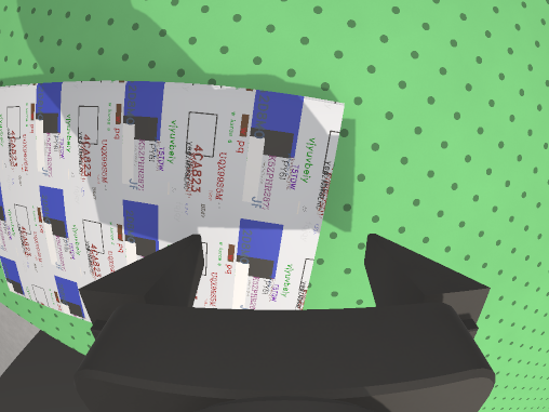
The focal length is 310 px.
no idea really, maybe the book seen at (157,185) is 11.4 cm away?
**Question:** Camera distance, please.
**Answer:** 15.4 cm

